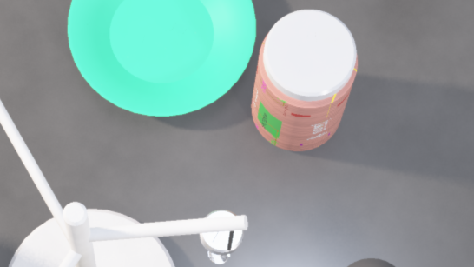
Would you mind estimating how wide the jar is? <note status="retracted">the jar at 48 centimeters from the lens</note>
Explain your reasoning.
Depth ≈ 123.0 cm
Opposite edges: (258, 65), (348, 95)
Size in the image = √((348 − 258)² + (95 − 65)²) = 95 px
Focal length ≈ 1670 px
Real size = depth × size in the image / focal length = 123.0 × 95 / 1670 = 7.0 cm
